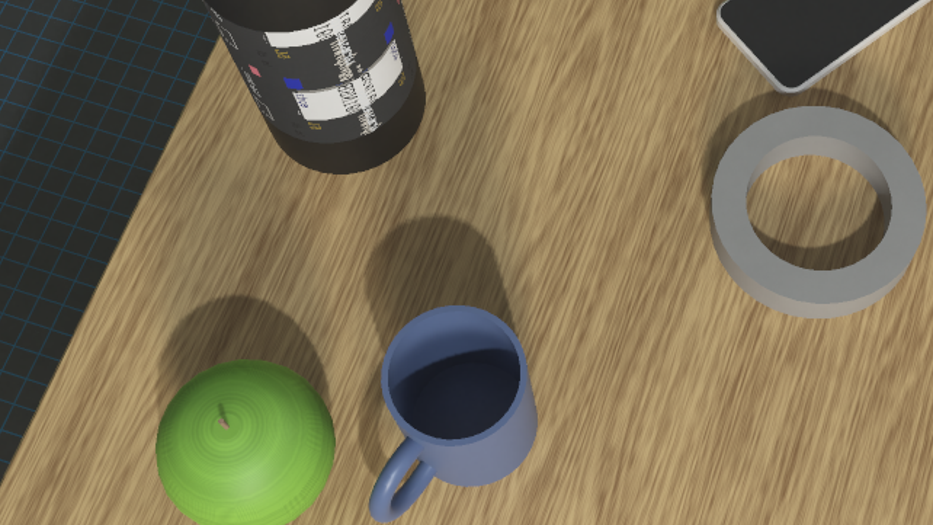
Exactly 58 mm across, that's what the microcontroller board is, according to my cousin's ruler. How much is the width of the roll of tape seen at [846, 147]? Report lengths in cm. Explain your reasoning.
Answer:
Depth ≈ 76.3 cm
Opposite edges: (714, 178), (918, 246)
Size in the image = √((918 − 714)² + (246 − 178)²) = 215 px
Focal length ≈ 1470 px
Actual size = depth × size in the image ÷ focal length = 76.3 × 215 ÷ 1470 = 11.2 cm
